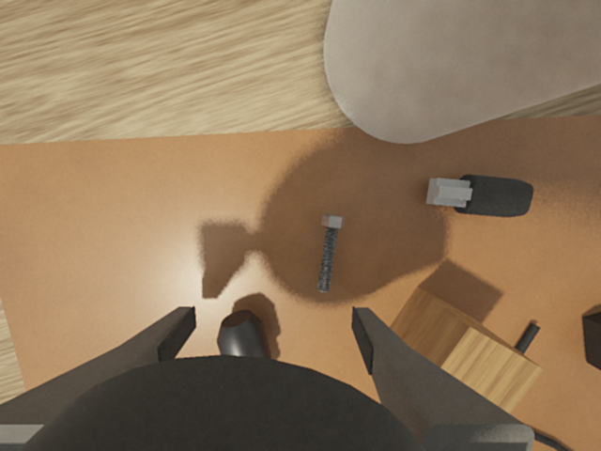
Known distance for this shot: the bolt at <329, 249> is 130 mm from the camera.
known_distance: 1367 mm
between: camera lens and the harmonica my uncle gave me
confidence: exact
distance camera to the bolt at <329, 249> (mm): 130
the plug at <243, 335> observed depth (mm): 120
